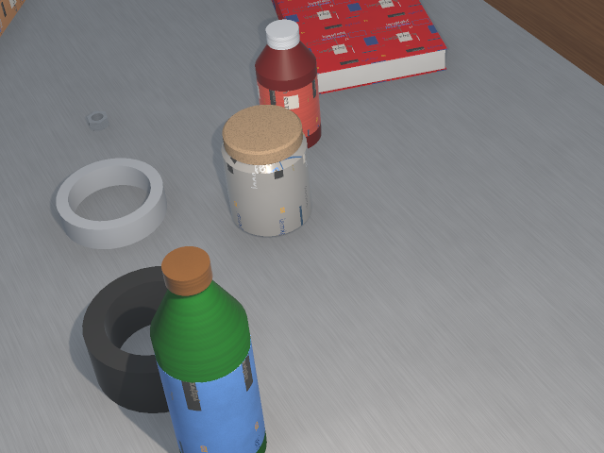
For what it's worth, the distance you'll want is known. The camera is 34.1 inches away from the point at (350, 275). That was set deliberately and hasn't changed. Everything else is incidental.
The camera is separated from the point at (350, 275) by 34.1 inches.
